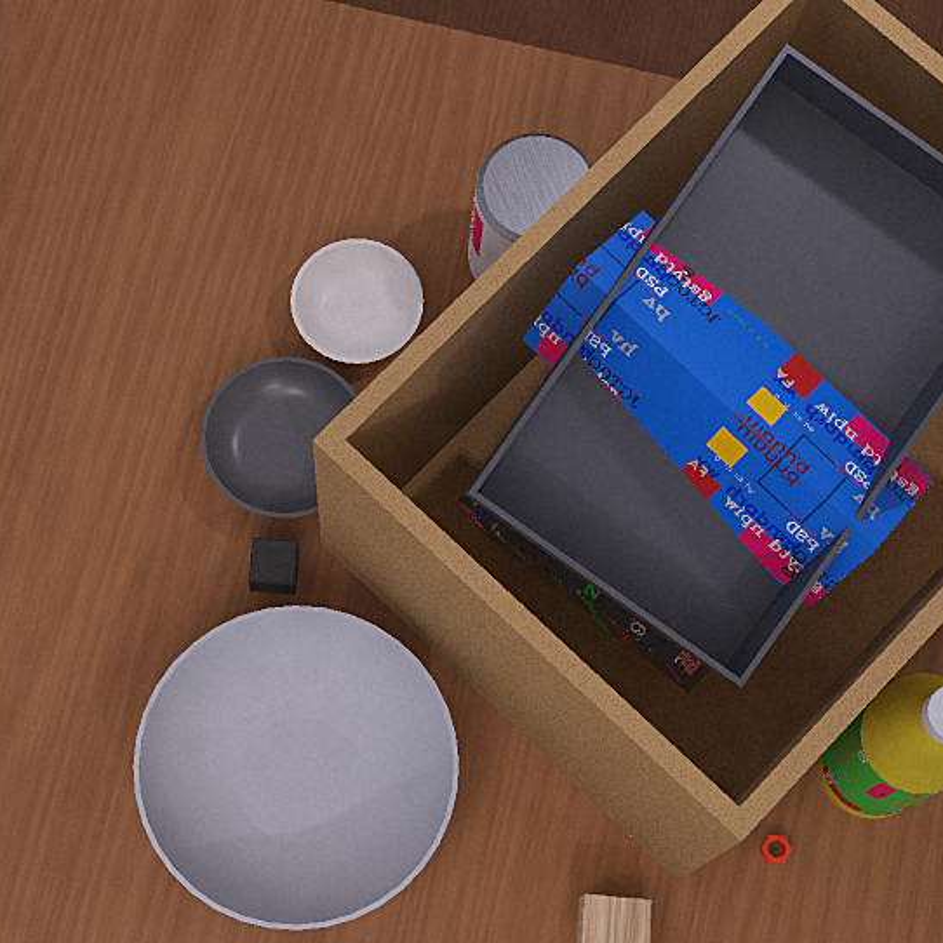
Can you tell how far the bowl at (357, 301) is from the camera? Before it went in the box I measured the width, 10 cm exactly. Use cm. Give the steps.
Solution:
Real size = 10.0 cm (from the question)
Edges: (291, 300), (421, 300)
Size in pixels = 421 - 291 = 130 px
Focal length ≈ 2060 px
Distance from the camera = focal length · real size / size in pixels = 2060 · 10.0 / 130 = 158.5 cm
